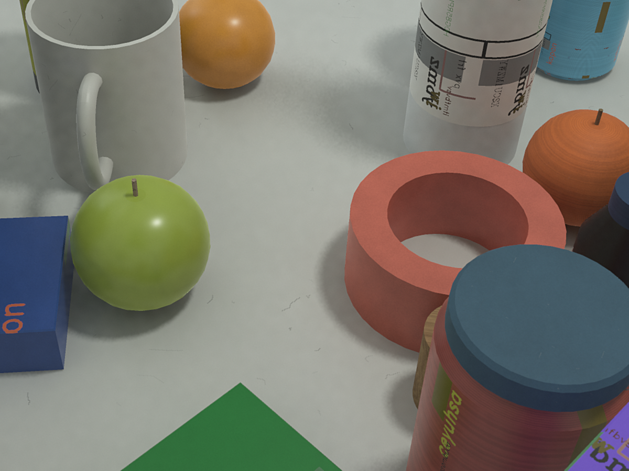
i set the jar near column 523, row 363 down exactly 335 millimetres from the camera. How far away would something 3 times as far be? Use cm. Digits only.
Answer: 100.5
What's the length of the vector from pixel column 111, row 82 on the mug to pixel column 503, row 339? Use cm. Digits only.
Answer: 29
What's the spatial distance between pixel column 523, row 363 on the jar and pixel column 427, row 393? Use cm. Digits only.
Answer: 5.6
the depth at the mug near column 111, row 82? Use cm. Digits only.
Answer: 53.3
